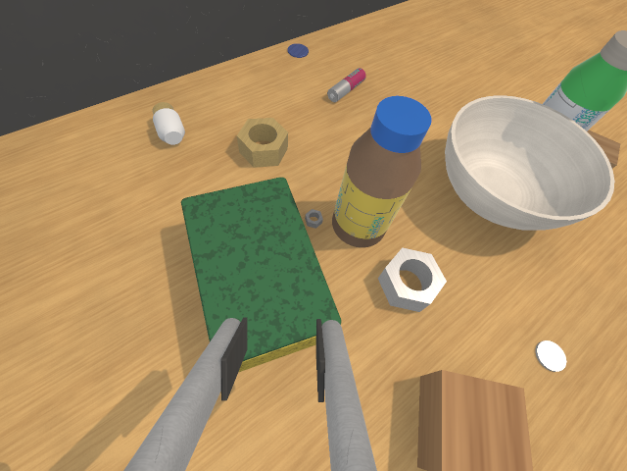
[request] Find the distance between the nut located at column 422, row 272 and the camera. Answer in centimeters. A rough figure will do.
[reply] 25
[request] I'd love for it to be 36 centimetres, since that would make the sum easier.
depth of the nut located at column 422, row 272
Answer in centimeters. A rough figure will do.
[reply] 25
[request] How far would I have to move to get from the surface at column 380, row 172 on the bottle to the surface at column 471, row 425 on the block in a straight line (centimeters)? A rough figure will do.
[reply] 15
